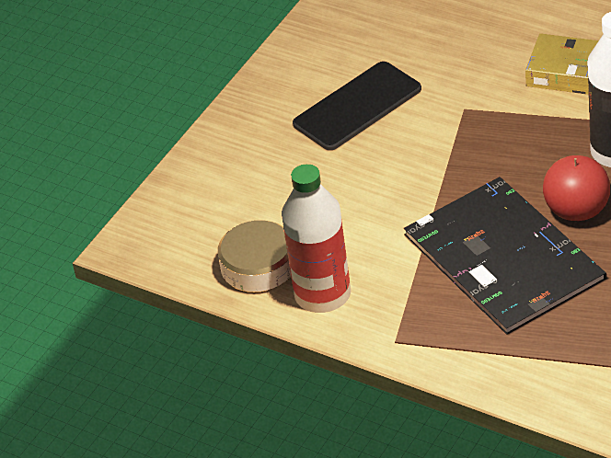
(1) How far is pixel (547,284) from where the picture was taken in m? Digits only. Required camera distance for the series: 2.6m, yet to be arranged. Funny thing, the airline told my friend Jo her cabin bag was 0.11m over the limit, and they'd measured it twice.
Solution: 2.5
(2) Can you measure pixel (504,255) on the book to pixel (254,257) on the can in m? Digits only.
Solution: 0.3
